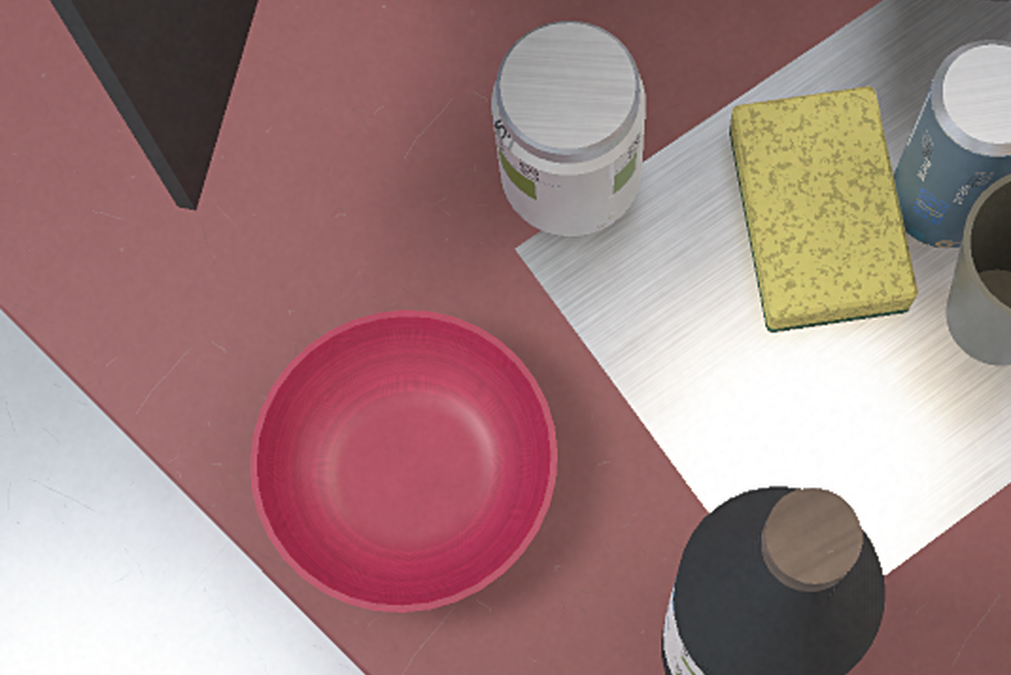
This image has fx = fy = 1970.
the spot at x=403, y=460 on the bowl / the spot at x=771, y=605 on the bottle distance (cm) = 29.7
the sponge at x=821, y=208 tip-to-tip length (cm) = 11
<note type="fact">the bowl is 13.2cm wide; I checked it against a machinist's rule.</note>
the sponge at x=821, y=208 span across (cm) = 6.9
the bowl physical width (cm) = 13.2
